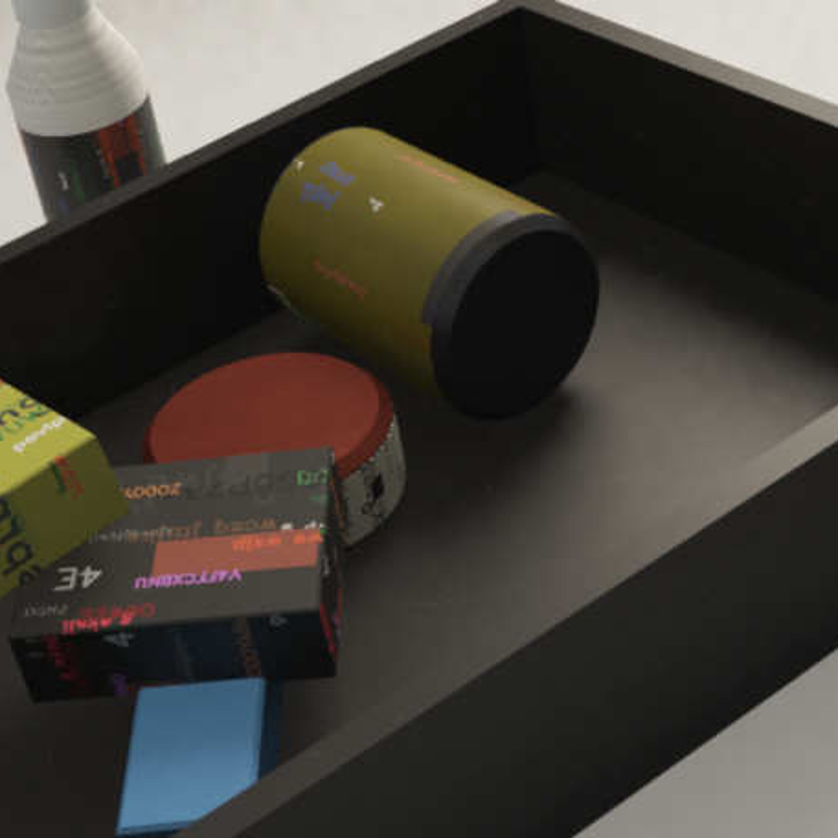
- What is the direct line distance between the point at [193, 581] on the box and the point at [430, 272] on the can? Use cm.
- 15 cm
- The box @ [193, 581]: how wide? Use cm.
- 9.5 cm
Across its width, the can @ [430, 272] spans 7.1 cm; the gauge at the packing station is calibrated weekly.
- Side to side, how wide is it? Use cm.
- 7.1 cm
